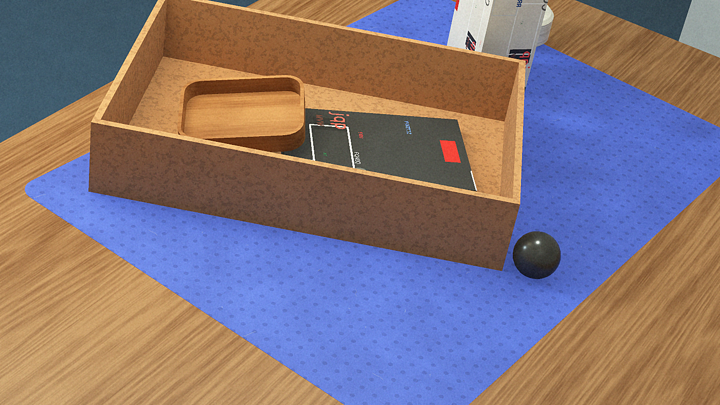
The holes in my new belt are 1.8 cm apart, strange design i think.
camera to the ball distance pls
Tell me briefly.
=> 117.3 cm from the camera.
